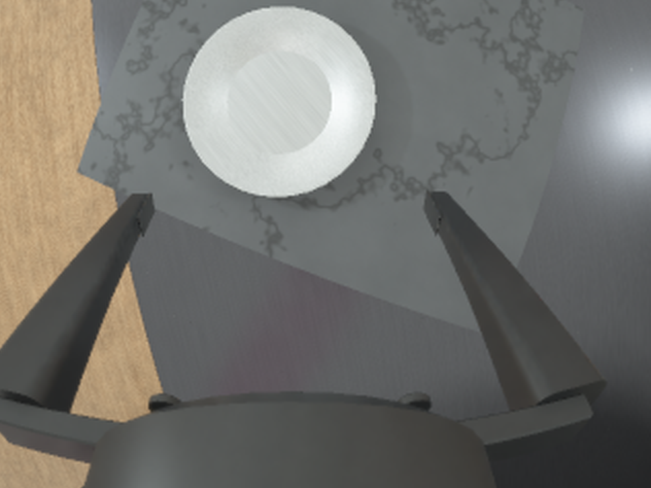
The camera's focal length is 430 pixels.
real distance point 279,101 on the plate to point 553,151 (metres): 0.244
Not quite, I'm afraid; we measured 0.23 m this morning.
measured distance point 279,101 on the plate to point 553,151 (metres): 0.23
